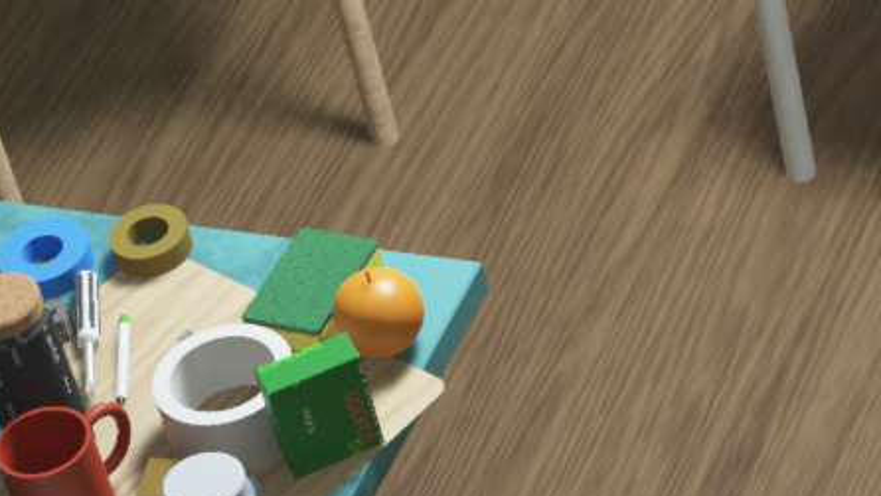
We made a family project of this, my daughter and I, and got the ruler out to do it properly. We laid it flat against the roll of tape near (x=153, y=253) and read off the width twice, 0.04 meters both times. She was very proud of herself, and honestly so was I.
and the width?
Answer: It's 0.04 meters.
